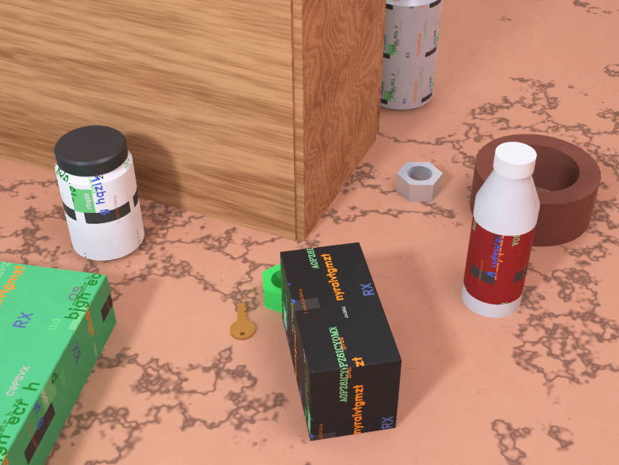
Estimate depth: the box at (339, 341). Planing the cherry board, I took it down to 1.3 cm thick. 59.1 cm from the camera.
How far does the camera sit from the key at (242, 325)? Looks like 70.2 cm.
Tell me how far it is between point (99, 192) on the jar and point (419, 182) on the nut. The distance is about 30 cm.
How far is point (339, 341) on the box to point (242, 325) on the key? I'd say 13.4 cm.
